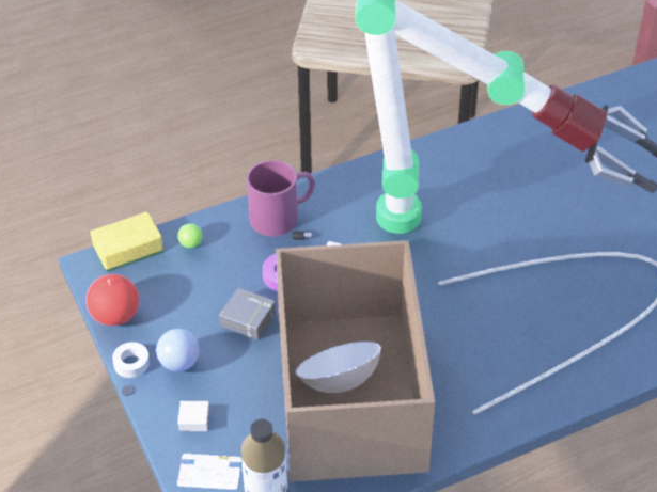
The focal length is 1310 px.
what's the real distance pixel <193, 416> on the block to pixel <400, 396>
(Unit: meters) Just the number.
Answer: 0.31
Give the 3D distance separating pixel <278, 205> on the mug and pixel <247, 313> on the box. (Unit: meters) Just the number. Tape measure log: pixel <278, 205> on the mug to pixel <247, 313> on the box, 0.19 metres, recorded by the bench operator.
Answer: 0.19
